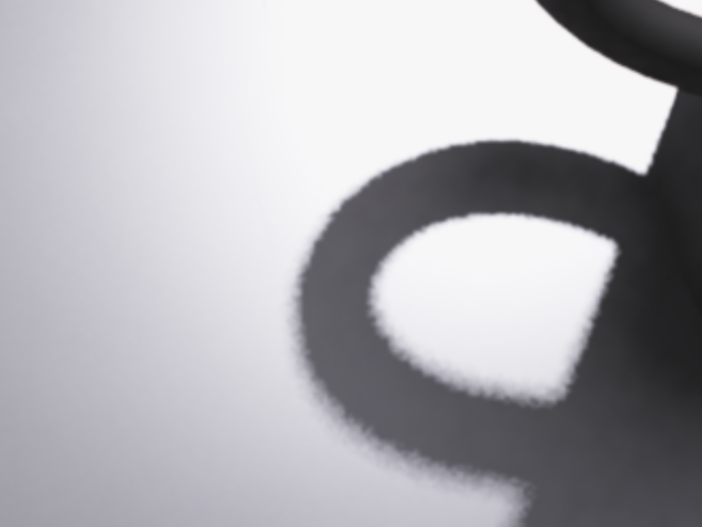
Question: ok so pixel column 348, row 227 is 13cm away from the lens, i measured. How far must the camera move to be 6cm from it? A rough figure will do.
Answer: 7cm

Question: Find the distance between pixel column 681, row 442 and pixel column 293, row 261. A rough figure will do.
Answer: roughly 5cm

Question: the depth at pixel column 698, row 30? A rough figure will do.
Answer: roughly 12cm

